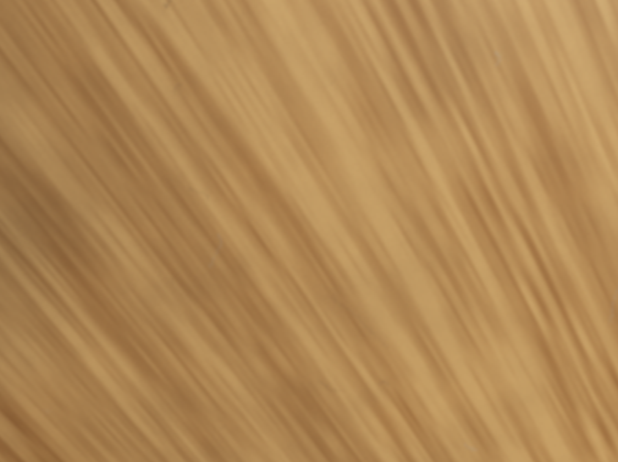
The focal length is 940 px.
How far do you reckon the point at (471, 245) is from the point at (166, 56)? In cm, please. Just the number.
11.6
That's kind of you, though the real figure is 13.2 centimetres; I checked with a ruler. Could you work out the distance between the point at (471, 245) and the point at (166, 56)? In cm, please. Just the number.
13.2
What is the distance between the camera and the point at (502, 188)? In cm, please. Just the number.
33.9
